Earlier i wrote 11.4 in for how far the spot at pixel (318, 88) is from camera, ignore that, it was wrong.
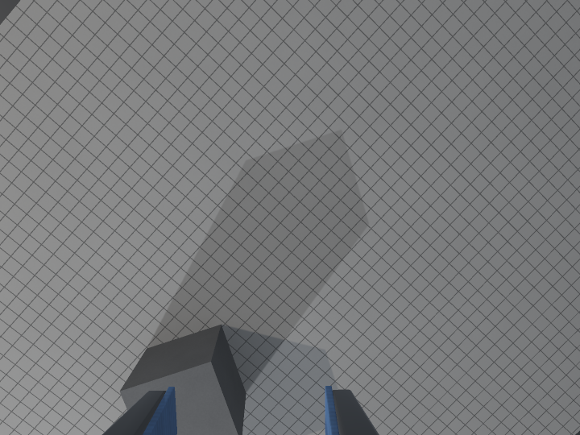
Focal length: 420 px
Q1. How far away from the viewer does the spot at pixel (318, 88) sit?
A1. 9.3 in.

